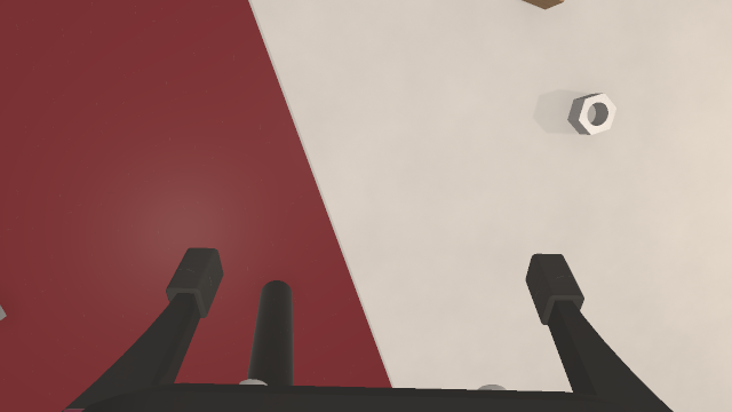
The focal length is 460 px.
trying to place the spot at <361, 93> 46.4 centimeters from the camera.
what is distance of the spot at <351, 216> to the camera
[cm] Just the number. 39.9
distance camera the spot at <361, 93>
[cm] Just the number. 38
